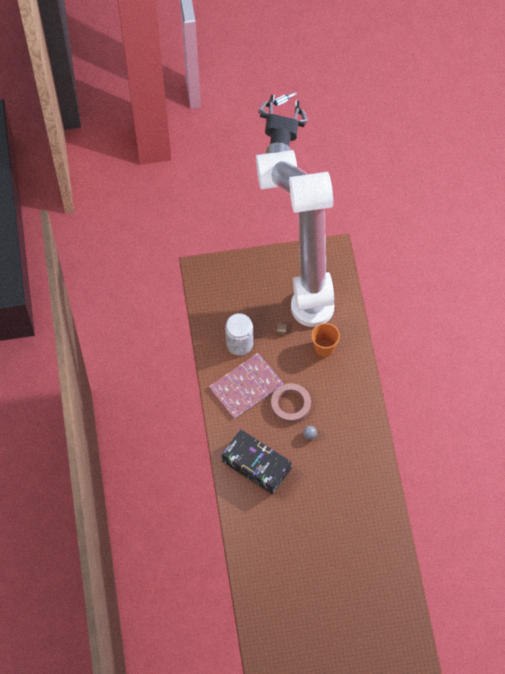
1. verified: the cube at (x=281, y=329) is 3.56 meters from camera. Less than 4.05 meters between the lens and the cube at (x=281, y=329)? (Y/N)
Y
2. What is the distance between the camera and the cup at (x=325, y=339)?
3.57 meters
